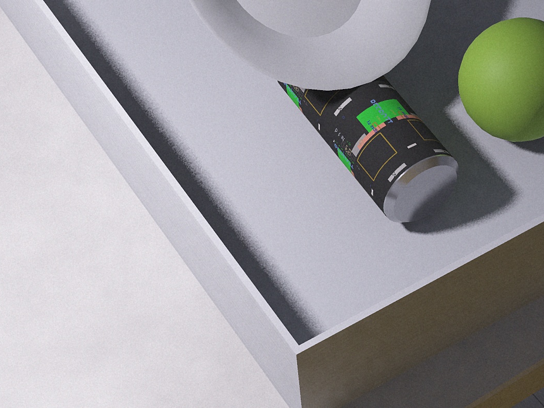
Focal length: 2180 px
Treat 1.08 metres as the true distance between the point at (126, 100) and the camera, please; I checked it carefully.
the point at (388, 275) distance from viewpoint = 1.01 metres.
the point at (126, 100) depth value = 1.08 metres.
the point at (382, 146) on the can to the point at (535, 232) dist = 0.09 metres.
